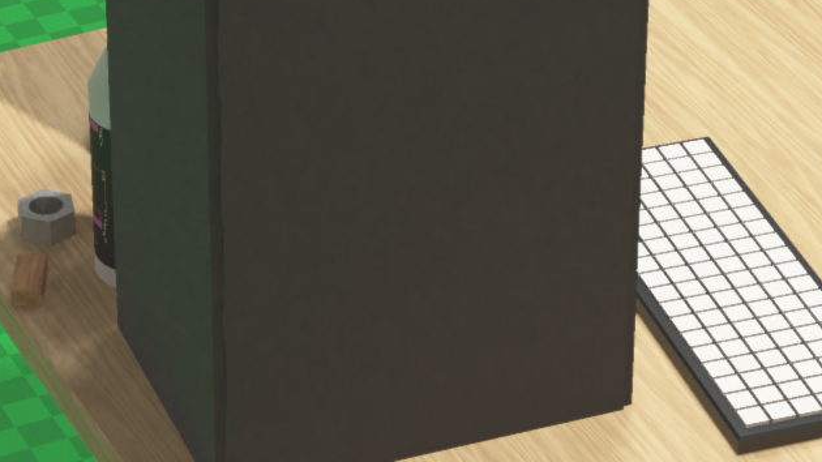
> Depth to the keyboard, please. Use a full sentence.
In camera coordinates, the keyboard has a depth of 2.67 metres.
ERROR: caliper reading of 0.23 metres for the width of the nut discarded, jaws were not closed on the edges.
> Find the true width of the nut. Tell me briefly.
Width-wise, the nut comes in at 0.04 metres.
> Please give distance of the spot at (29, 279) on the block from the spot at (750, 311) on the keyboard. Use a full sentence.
The distance from the spot at (29, 279) on the block to the spot at (750, 311) on the keyboard is 0.5 metres.
